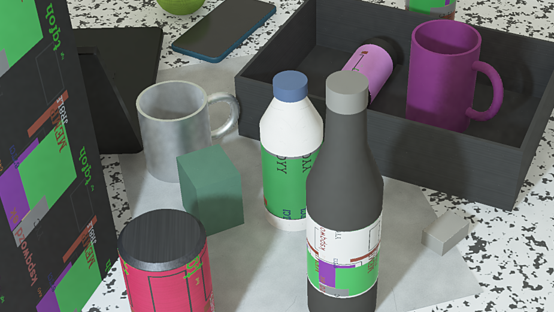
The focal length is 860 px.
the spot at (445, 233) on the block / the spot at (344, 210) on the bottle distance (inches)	7.2
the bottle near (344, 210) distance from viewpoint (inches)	25.2
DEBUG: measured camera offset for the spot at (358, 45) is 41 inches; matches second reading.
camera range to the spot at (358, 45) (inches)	41
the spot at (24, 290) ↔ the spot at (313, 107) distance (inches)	11.2
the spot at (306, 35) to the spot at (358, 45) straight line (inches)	2.5
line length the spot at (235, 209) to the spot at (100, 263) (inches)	5.2
